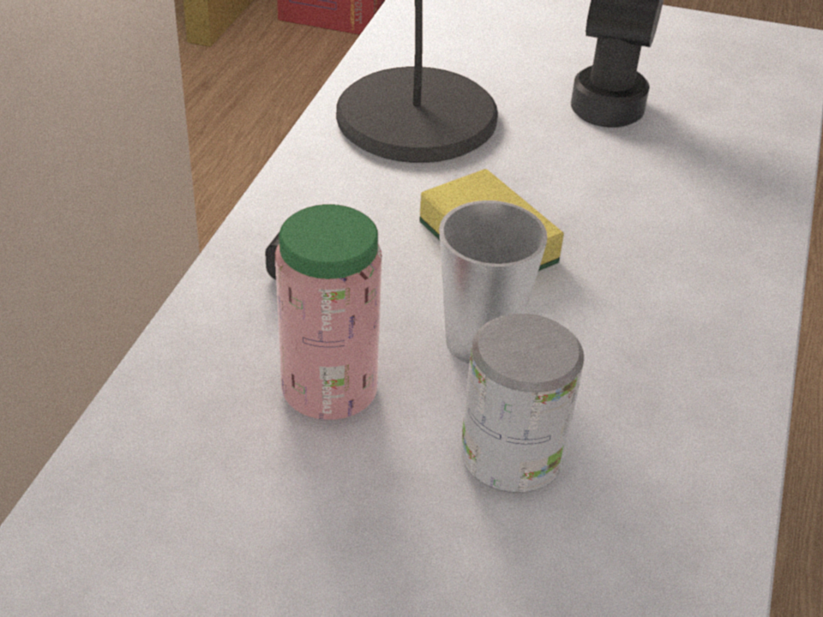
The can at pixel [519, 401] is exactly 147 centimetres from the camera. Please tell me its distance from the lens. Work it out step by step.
Depth ~ 147.0 cm (given)
There's nothing to calculate: the depth is 147.0 cm.
